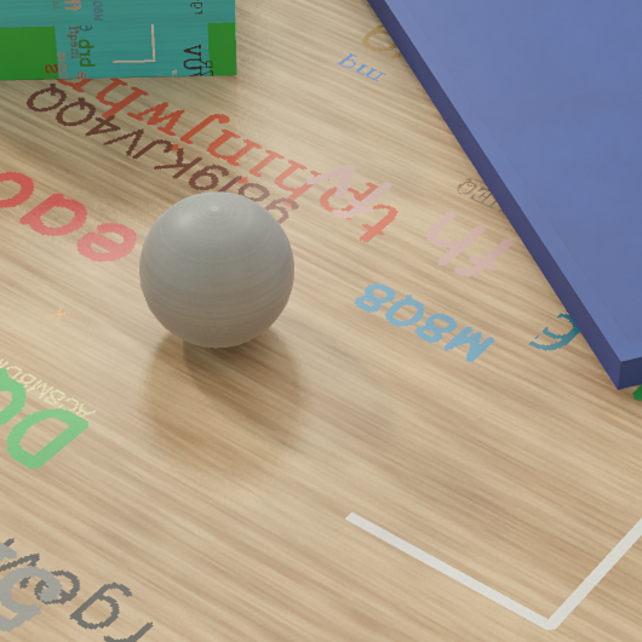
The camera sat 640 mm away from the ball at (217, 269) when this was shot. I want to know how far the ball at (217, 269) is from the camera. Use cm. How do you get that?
Distance ≈ 64.0 cm, as given
No estimate is needed, so the answer is 64.0 cm.
